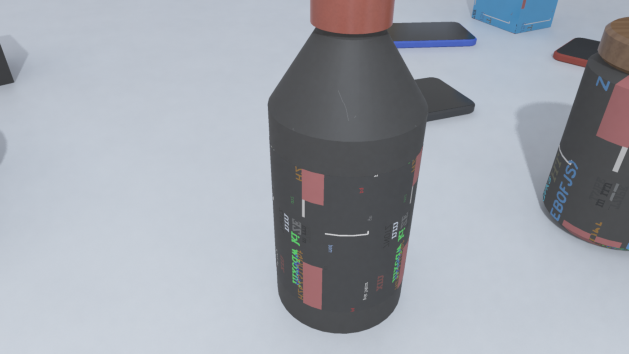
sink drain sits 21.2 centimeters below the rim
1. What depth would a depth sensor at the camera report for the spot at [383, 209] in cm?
18.8 centimeters
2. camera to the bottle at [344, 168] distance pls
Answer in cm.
17.3 centimeters
